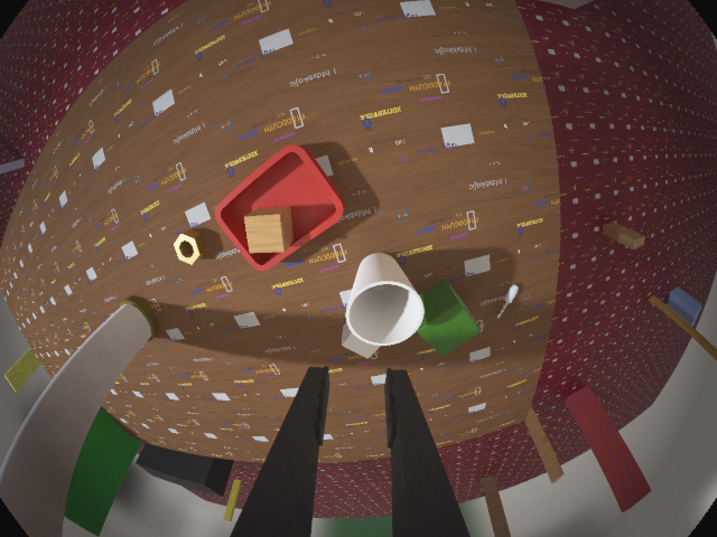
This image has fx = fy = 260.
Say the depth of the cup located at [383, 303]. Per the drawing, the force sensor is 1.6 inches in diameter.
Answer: 12.1 inches
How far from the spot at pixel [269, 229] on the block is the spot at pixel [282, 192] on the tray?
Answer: 2.1 inches
